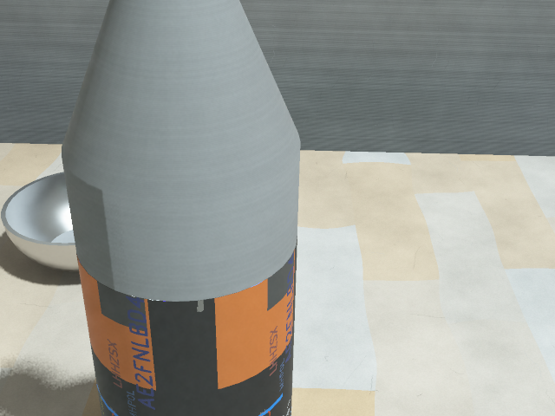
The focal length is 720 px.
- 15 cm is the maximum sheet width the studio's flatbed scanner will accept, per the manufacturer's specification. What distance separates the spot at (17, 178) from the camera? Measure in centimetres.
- Relative to the camera, the spot at (17, 178) sits at a depth of 59.3 cm.
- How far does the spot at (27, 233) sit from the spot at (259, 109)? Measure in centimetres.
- The spot at (259, 109) and the spot at (27, 233) are 33.4 cm apart.
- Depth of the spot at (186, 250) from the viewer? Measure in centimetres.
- Along the camera's viewing axis, the spot at (186, 250) is 20.8 cm out.
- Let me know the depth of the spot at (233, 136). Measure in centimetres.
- The distance from the camera to the spot at (233, 136) is 20.1 cm.
